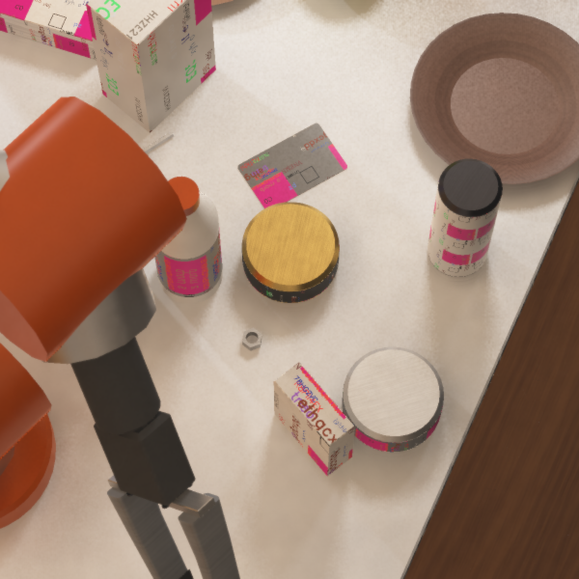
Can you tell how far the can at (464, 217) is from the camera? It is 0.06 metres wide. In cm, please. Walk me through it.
True size ≈ 6.0 cm (given)
Edges: (433, 211), (494, 223)
Size in pixels = √((494 − 433)² + (223 − 211)²) = 62 px
Focal length ≈ 1880 px
Depth = focal length × true size / size in pixels = 1880 × 6.0 / 62 = 181.9 cm
